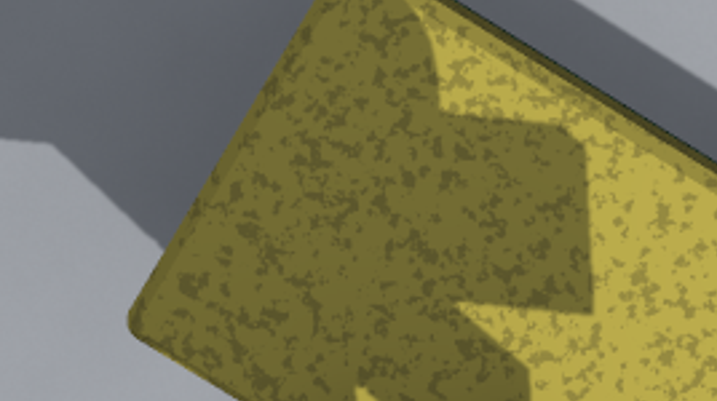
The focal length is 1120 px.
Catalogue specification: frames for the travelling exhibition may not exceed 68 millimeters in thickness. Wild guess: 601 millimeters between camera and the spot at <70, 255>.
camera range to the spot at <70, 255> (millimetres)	182
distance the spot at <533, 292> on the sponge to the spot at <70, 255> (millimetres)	79
